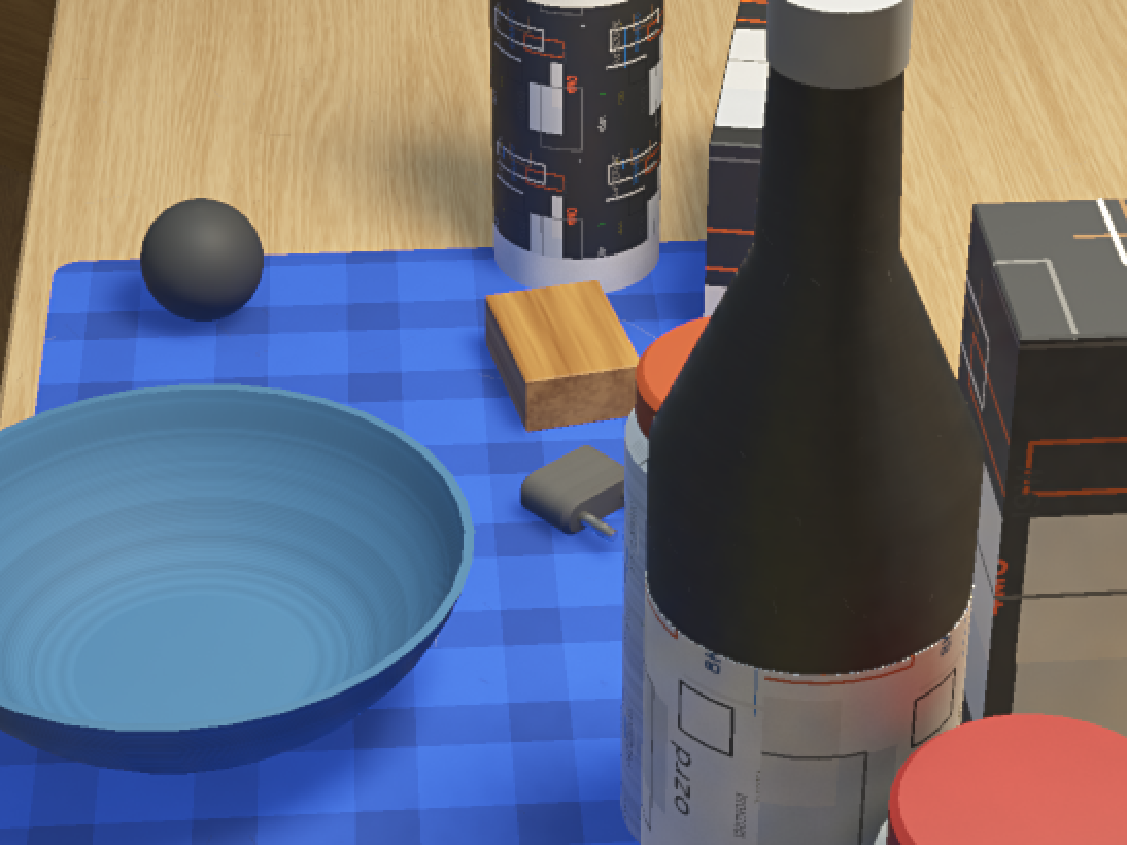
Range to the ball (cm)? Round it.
106 centimeters

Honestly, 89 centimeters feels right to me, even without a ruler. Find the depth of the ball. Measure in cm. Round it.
106 centimeters

